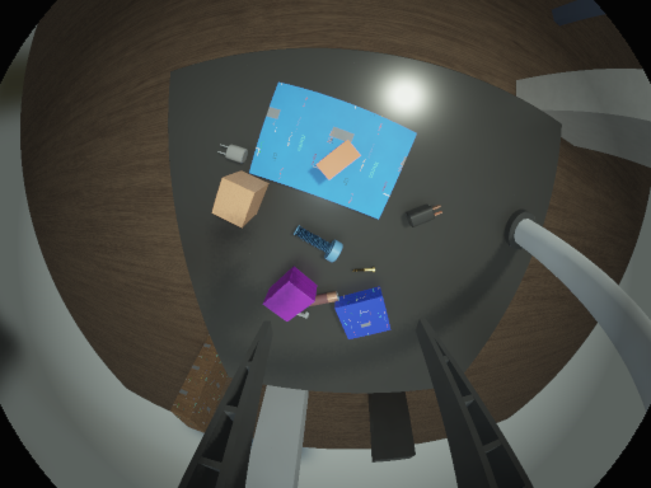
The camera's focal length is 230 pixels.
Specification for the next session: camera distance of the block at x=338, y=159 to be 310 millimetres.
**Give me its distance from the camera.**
294 millimetres.

